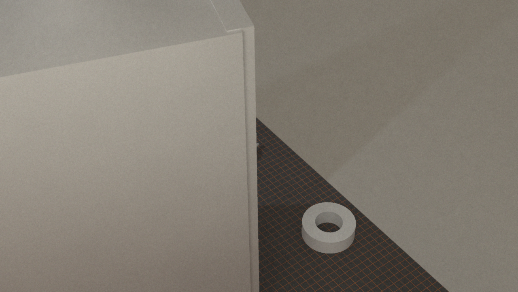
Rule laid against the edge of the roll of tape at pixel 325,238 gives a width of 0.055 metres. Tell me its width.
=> 0.055 metres.
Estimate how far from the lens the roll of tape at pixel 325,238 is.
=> About 0.719 metres.
